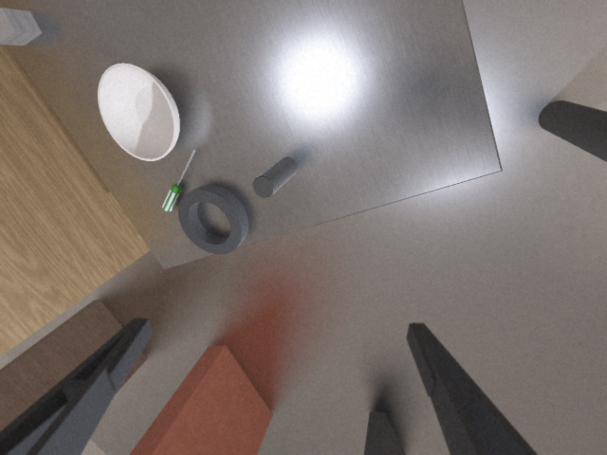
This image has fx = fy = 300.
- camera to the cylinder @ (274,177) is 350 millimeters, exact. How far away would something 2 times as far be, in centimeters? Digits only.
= 70
